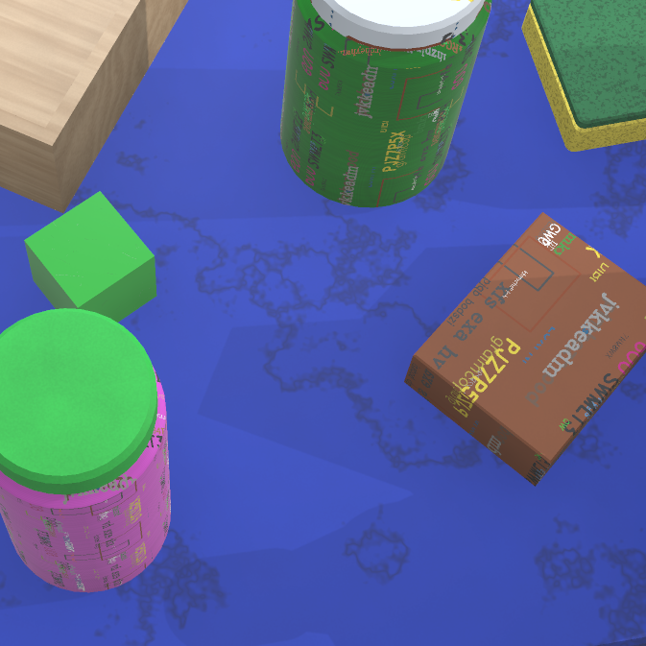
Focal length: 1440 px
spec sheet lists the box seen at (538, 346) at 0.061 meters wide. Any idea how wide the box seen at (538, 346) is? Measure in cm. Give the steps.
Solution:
Real size ≈ 6.1 cm (given)
There's nothing to calculate: the width is 6.1 cm.
